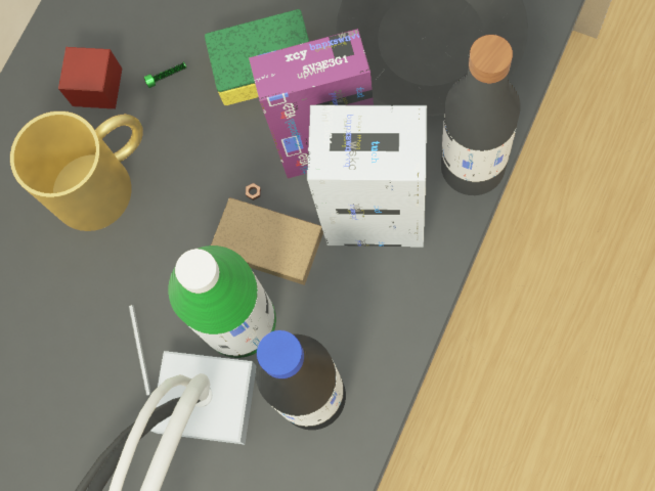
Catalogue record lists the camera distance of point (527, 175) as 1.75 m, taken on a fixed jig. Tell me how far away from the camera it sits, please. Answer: Depth: 1.75 m.
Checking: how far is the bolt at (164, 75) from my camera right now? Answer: It's 0.99 m away.
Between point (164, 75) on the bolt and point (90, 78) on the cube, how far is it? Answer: 0.073 m
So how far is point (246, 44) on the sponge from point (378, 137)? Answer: I get 0.251 m.
